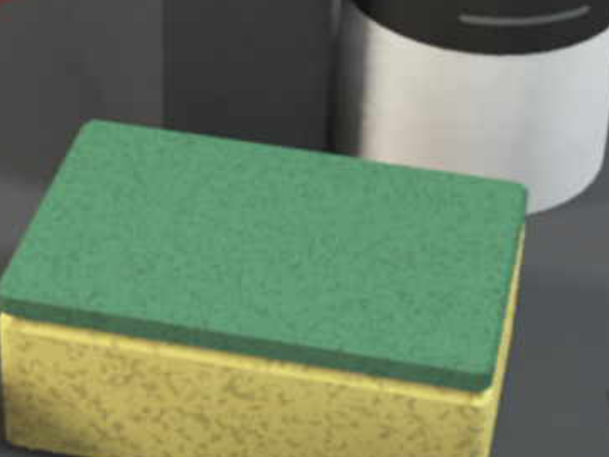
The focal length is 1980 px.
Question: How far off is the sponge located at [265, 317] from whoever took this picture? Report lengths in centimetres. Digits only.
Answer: 33.1

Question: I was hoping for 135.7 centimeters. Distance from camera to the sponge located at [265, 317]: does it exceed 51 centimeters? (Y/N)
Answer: N.

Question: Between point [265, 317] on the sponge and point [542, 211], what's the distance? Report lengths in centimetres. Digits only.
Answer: 10.8

